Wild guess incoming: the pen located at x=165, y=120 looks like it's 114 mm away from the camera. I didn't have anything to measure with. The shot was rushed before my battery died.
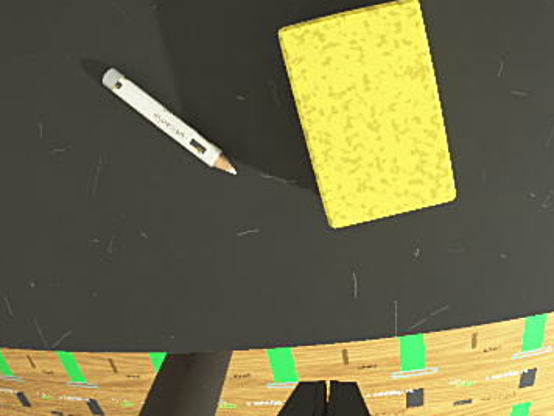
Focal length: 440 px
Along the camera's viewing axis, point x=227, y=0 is 211 mm out.
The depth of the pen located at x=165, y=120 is 228 mm.
